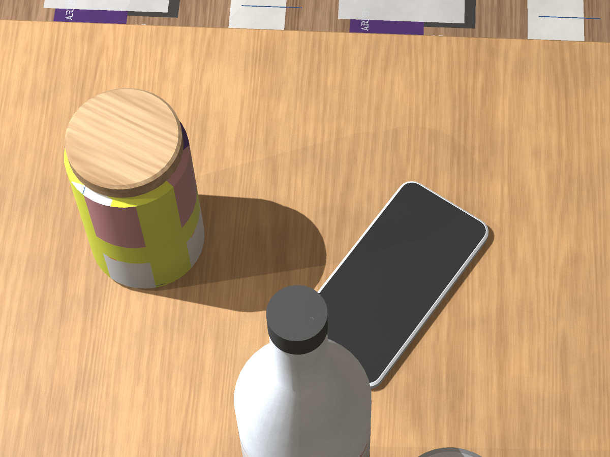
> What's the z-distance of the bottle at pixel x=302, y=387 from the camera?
~82.8 centimetres
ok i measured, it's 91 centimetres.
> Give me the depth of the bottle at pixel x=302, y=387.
91 centimetres
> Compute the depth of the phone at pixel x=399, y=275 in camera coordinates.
~122.5 centimetres
